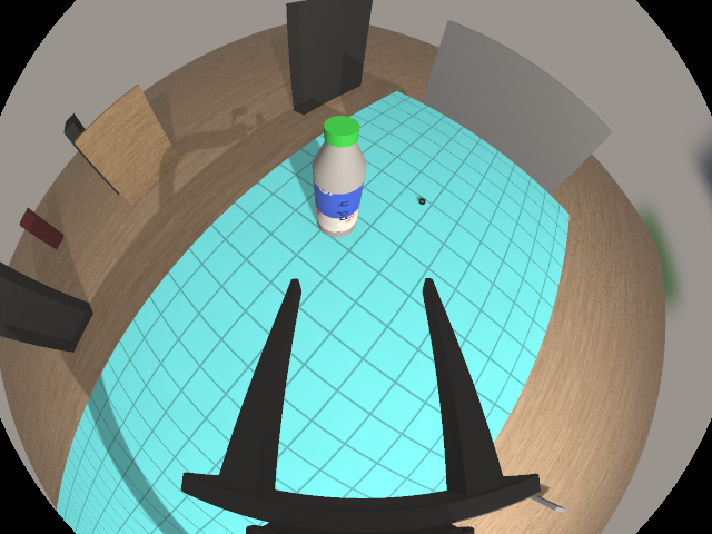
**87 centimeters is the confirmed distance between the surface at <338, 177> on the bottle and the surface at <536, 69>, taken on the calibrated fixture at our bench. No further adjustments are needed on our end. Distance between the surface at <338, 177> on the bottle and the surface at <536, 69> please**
87 centimeters

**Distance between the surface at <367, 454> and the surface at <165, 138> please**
Around 276 centimeters

